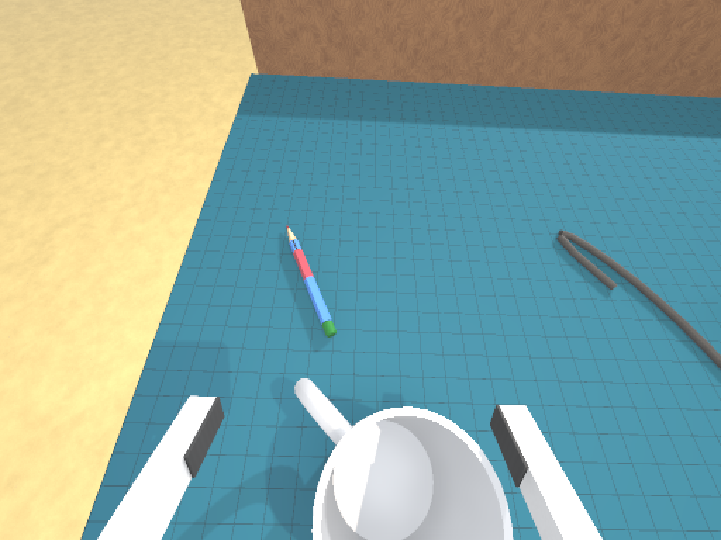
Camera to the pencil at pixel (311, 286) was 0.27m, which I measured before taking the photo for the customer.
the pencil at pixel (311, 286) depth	0.27m.
